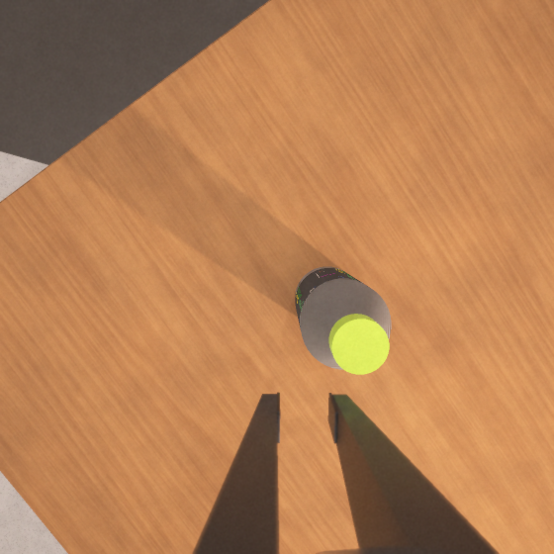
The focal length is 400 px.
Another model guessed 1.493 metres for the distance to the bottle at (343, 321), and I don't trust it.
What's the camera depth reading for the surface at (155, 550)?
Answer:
0.39 metres
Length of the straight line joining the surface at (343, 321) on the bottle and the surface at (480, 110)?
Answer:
0.249 metres
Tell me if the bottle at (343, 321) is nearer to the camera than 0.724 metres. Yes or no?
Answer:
yes
